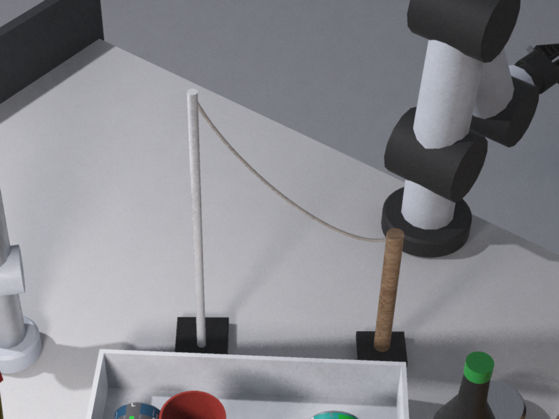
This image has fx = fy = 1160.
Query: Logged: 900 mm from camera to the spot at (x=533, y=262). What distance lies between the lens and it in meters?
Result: 0.9 m
